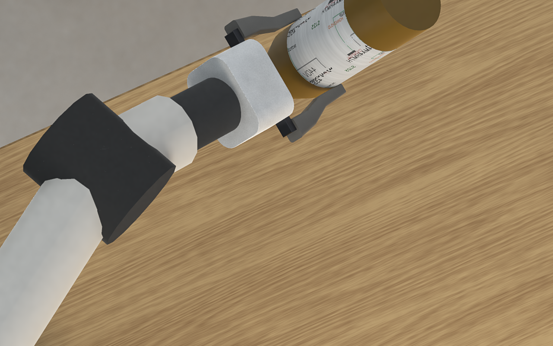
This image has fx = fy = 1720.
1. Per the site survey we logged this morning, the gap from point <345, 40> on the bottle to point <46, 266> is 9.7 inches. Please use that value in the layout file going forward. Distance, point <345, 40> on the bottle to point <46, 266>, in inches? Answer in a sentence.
It's 9.7 inches.
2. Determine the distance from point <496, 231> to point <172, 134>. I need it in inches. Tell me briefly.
13.8 inches
